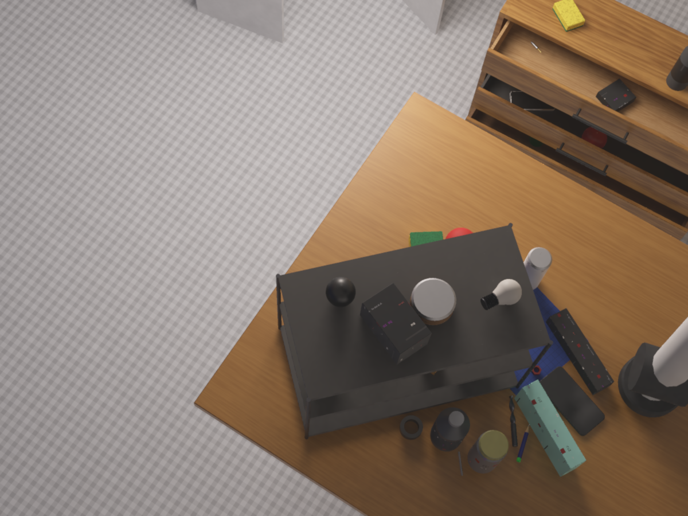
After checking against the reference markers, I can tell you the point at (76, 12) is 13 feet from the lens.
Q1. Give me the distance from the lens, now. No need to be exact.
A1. The stated value is 13 feet.

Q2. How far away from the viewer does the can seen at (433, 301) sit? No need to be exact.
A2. 7 feet from the camera.

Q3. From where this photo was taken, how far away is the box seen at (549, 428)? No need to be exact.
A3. That's 8 feet.

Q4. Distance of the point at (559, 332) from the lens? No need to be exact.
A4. The depth is 8 feet.

